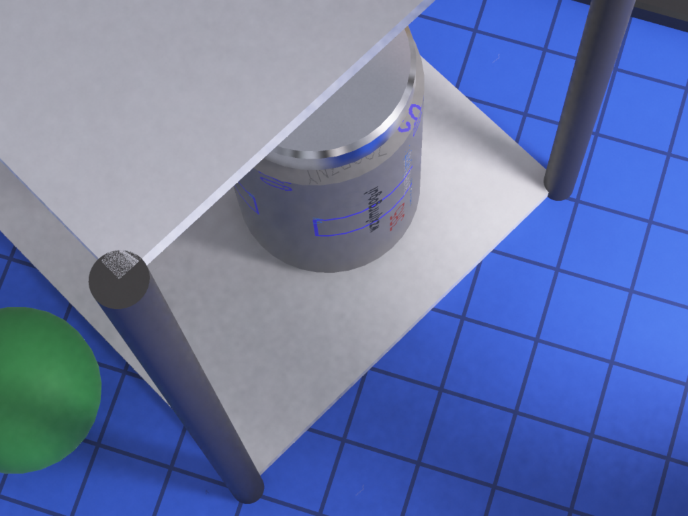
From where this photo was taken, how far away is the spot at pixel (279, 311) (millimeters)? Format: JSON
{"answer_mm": 649}
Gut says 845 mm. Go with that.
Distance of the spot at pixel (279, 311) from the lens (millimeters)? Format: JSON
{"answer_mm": 649}
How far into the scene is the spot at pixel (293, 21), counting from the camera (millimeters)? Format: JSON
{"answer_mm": 357}
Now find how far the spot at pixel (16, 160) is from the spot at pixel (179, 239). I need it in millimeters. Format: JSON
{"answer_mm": 311}
